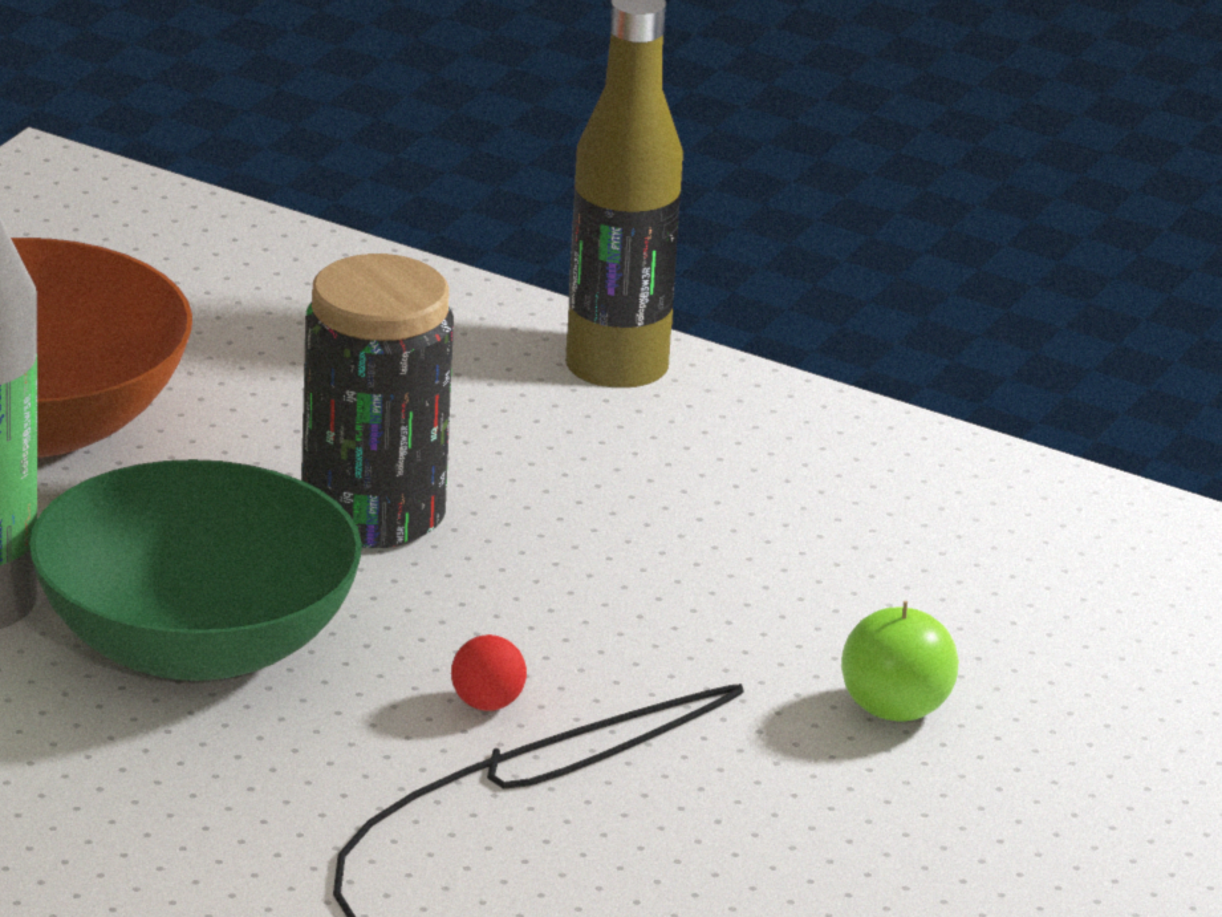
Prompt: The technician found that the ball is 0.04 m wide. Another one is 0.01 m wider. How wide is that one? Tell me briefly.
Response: That would be 0.05 m.

